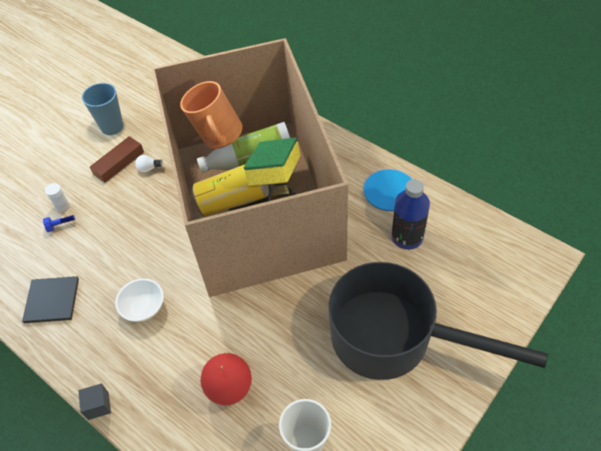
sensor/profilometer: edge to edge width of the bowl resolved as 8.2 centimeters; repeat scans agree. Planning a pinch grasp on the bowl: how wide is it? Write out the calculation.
Real size: about 8.2 cm (given)
No estimate is needed, so the answer is 8.2 cm.
